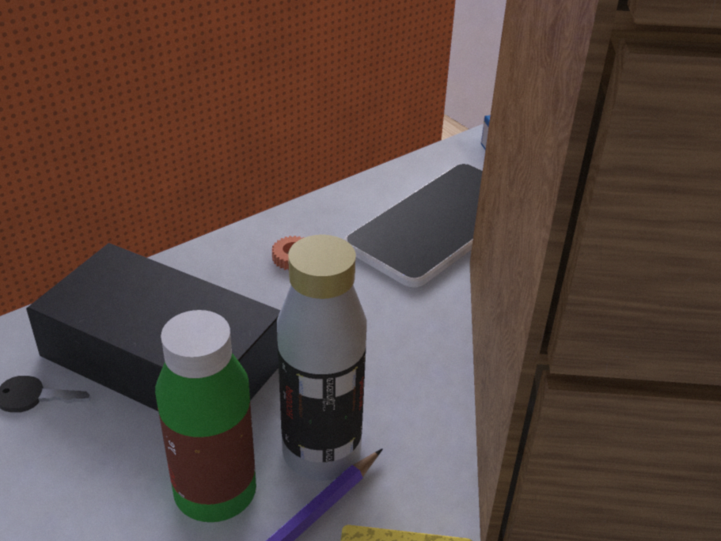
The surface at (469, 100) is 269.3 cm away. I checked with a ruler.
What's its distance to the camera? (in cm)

269.3 cm.

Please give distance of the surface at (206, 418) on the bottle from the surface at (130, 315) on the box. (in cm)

About 15 cm.

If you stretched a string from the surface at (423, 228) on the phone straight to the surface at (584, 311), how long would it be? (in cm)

About 37.3 cm.

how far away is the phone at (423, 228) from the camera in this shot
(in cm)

About 72.7 cm.

